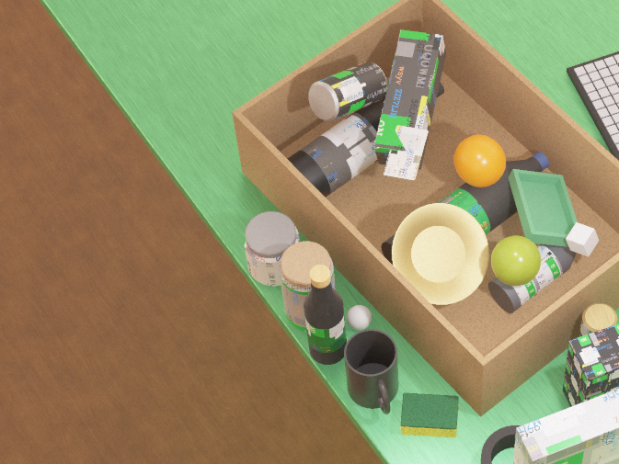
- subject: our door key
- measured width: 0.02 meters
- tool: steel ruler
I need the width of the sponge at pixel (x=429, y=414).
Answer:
~0.09 meters
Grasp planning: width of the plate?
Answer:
~0.16 meters
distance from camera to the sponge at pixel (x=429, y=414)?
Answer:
~2.66 meters
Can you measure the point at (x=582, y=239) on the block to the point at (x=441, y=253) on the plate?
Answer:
~0.22 meters
